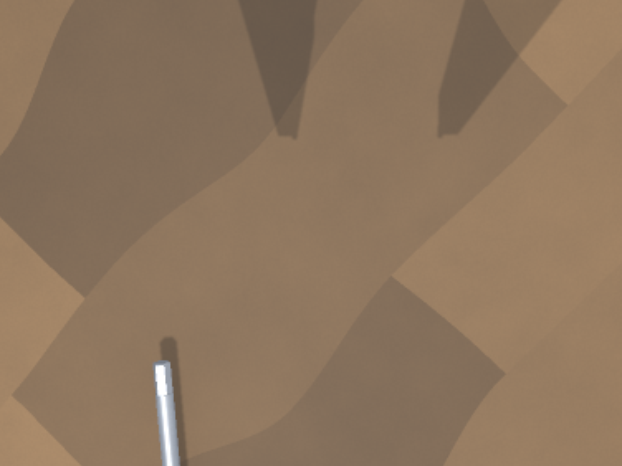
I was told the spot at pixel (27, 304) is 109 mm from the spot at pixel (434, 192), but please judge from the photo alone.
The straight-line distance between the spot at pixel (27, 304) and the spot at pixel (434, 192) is 134 mm.
